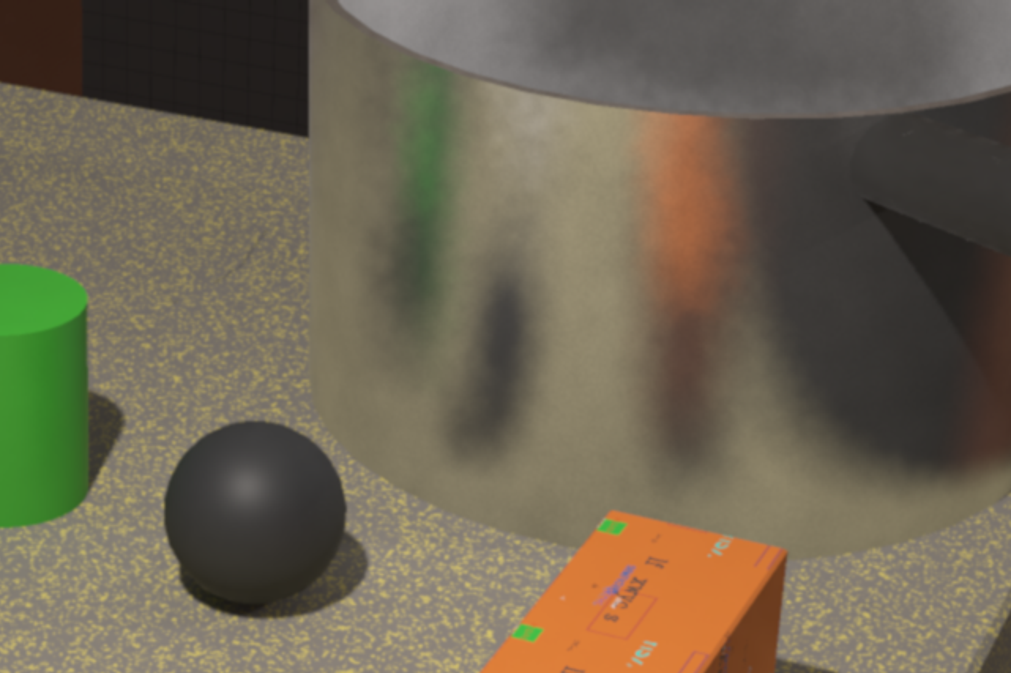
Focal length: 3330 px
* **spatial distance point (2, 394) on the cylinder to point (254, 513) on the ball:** 8 cm
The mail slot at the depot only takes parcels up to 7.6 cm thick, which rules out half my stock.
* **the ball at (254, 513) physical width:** 4 cm
